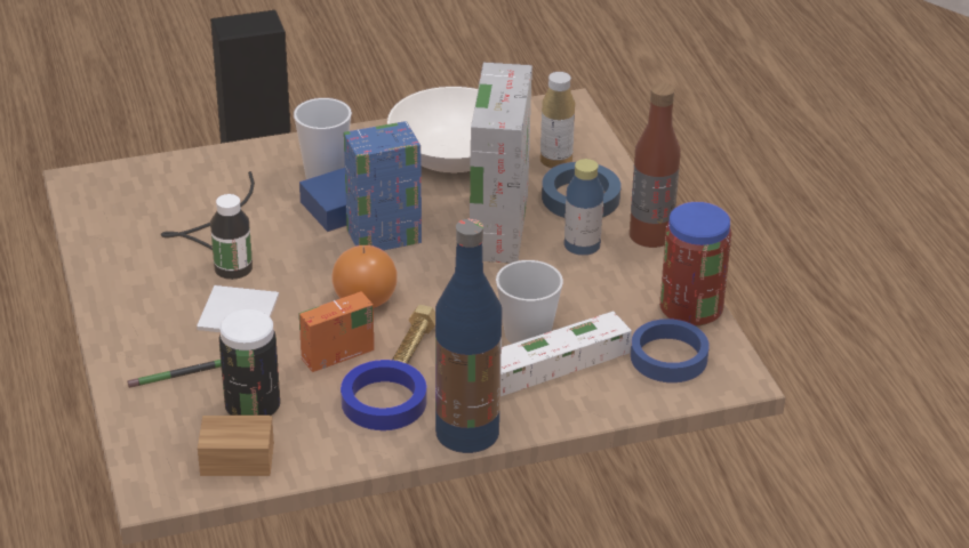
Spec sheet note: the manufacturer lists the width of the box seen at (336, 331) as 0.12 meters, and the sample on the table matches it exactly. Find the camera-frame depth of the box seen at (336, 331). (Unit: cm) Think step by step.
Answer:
Real span ~ 12.0 cm (from the question)
Opposite edges: (300, 344), (373, 319)
Apparent span = sqrt((373 - 300)**2 + (344 - 319)**2) = 77 px
Focal length ~ 1950 px
Depth = focal length * real span / apparent span = 1950 * 12.0 / 77 = 303.9 cm
